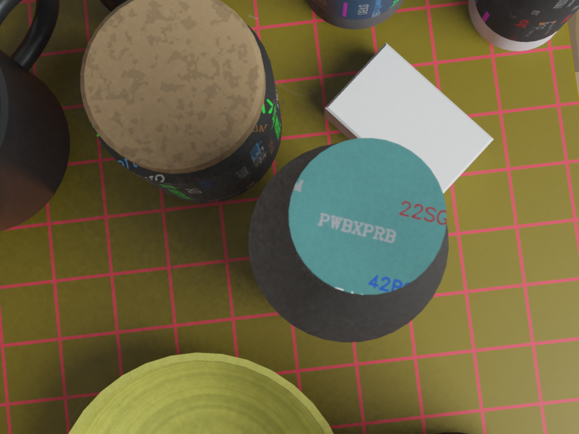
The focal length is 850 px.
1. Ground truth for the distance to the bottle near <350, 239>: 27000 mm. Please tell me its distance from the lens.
I think there's been a mix-up: it looks like 161 mm, not 27000 mm.
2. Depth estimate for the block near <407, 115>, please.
373 mm
